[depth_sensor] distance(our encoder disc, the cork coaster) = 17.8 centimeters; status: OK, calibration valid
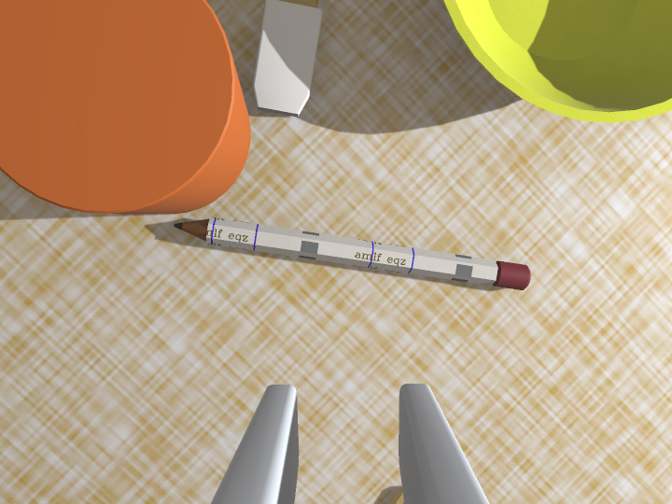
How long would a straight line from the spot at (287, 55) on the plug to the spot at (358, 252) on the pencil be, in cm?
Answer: 6.5 centimeters
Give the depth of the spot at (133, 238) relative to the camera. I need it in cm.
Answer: 19.9 centimeters
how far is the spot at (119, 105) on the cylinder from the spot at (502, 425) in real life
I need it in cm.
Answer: 16.1 centimeters
